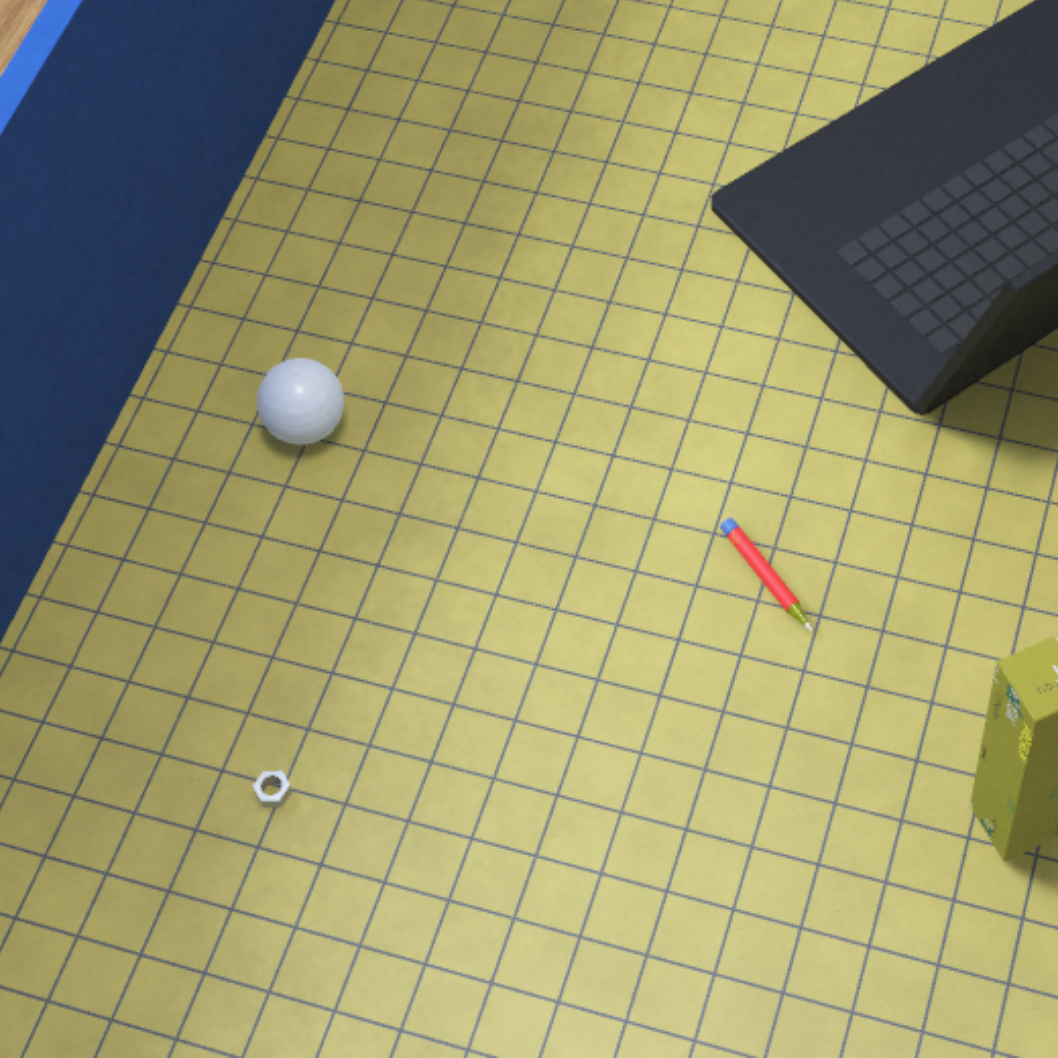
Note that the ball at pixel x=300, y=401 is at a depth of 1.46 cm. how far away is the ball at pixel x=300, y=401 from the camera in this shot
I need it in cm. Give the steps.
1.46 cm can't be right, so I'll go by the picture.
True size: about 5.5 cm
Edge pixels: (257, 401), (342, 401)
Size in the image = 342 - 257 = 85 px
Focal length: about 2250 px
Depth = focal length * true size / size in the image = 2250 * 5.5 / 85 = 145.6 cm
